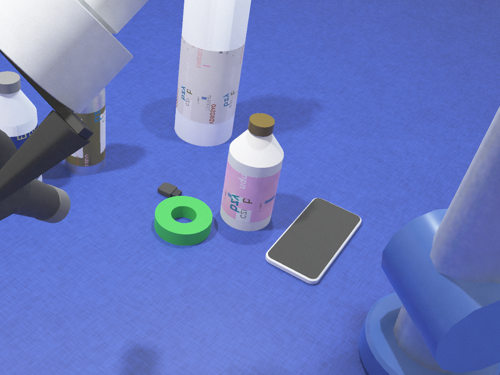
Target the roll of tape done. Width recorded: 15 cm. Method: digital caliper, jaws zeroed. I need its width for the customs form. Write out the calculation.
Actual size = 15.0 cm, as given
No estimate is needed, so the answer is 15.0 cm.
